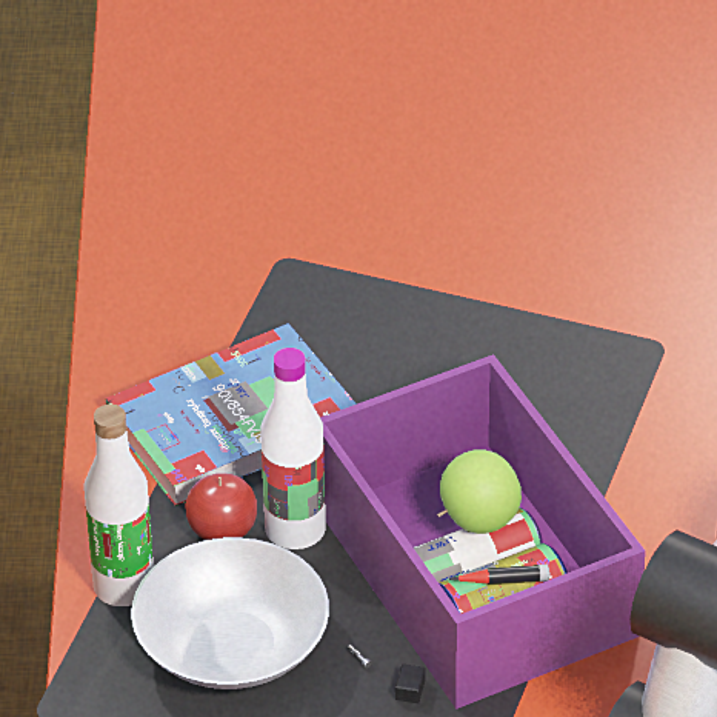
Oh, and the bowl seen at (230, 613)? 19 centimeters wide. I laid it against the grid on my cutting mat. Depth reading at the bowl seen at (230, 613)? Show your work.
True size ≈ 19.0 cm (from the question)
Endpoints: (133, 613), (328, 613)
Apparent size = 328 − 133 = 195 px
Focal length ≈ 3690 px
Distance = focal length × true size ÷ apparent size = 3690 × 19.0 ÷ 195 = 359.5 cm
